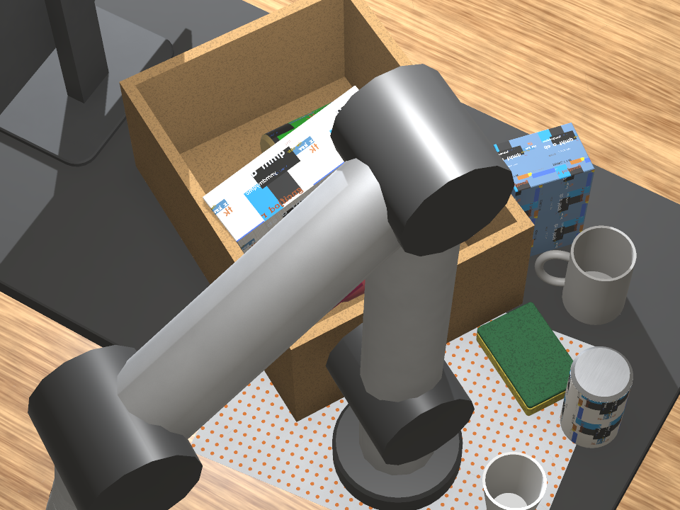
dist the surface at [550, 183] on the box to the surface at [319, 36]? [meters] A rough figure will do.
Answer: 0.4 m
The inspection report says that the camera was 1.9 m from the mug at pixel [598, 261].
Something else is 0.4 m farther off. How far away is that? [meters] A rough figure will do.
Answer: 2.3 m
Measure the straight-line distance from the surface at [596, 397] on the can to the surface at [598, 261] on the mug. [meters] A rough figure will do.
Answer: 0.2 m
